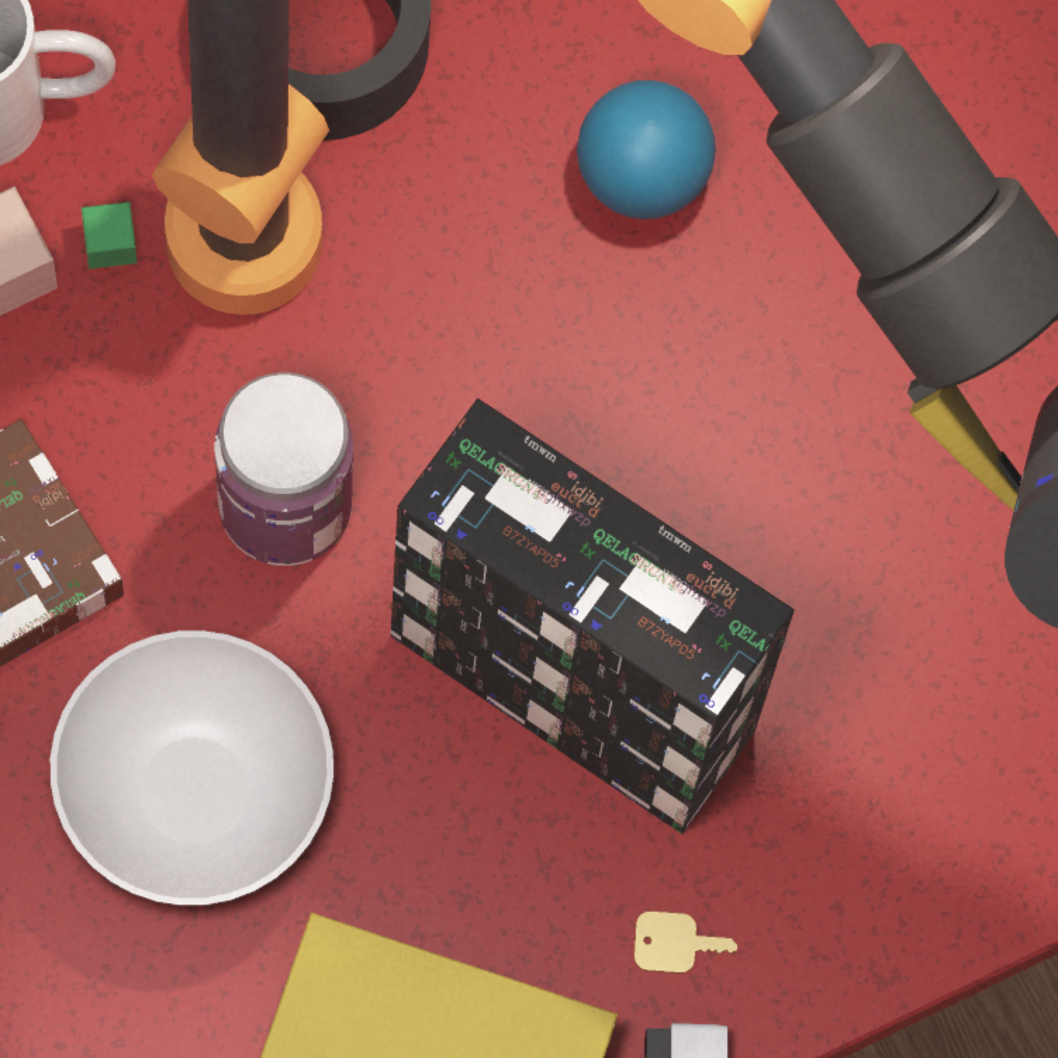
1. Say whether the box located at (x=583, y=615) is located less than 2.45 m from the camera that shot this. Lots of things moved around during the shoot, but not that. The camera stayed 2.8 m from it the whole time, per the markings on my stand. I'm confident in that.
nope
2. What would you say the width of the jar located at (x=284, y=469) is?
The width across the jar located at (x=284, y=469) works out to 0.08 m.
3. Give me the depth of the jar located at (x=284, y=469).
The range from the camera to the jar located at (x=284, y=469) is 2.95 m.
